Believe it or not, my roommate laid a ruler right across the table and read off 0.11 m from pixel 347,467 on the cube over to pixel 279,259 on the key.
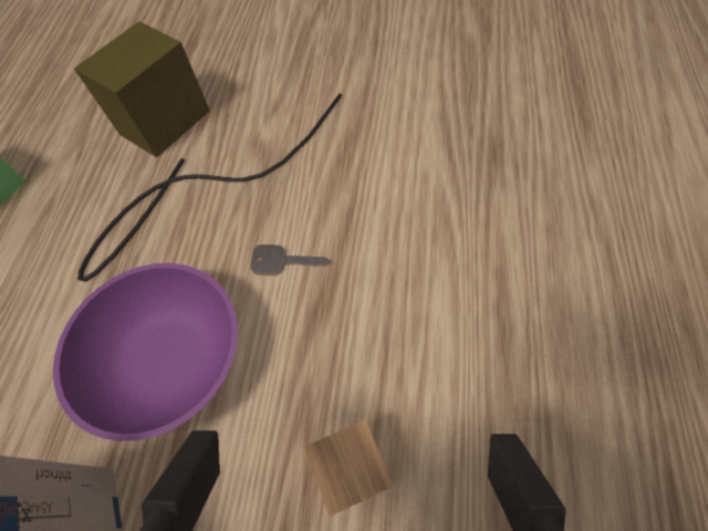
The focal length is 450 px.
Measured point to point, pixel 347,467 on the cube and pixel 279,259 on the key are 0.11 m apart.
